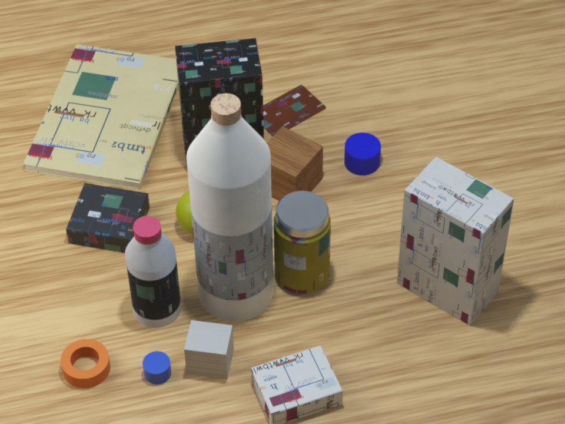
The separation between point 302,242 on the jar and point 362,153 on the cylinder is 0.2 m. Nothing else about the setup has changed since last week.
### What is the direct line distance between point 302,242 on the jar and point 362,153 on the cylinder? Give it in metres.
0.2 m, going by the figure you gave.

